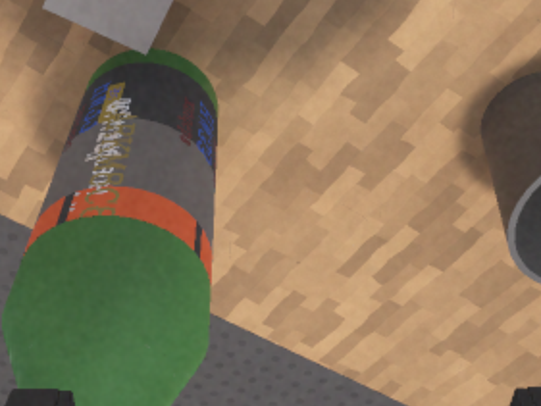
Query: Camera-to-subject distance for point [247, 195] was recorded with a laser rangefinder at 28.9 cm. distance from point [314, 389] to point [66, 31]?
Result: 97.5 cm
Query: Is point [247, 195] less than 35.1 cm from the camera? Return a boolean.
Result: true
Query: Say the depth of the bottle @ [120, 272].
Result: 15.7 cm
